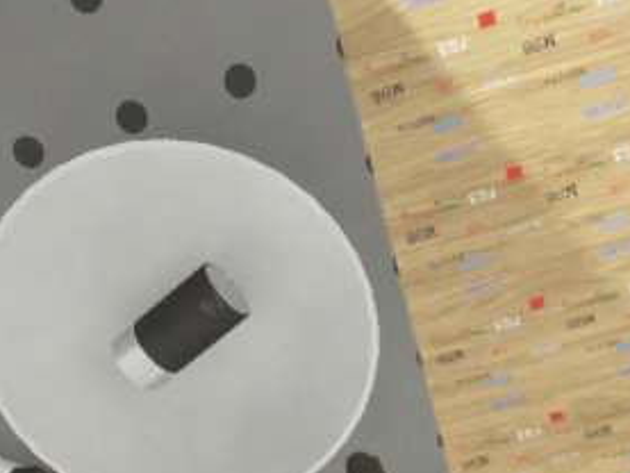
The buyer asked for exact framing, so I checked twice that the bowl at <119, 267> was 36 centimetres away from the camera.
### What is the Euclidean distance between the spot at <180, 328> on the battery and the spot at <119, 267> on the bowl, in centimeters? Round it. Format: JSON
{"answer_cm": 7}

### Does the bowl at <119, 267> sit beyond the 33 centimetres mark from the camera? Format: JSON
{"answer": true}

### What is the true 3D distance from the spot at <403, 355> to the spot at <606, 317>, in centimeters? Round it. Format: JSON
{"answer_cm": 121}

